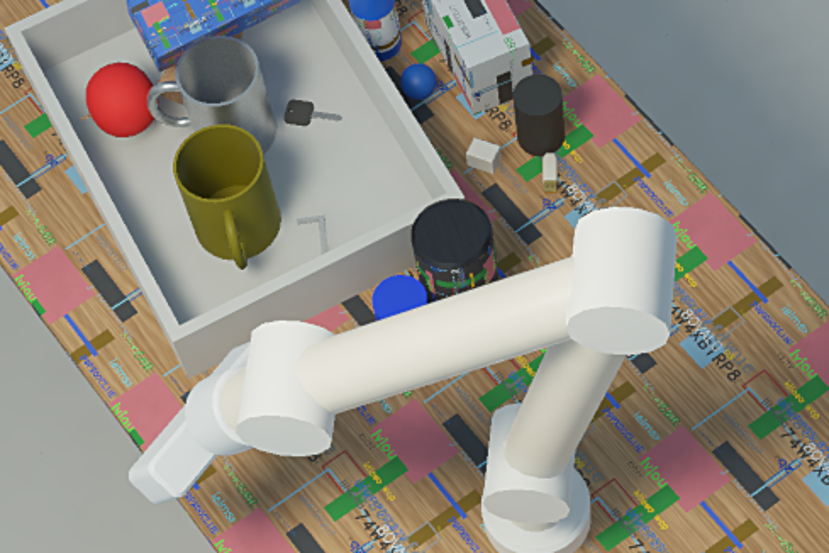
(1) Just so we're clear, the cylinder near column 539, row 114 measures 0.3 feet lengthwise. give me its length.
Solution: 0.3 feet
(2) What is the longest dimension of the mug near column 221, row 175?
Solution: ~0.5 feet
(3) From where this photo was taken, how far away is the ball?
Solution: ~8.2 feet
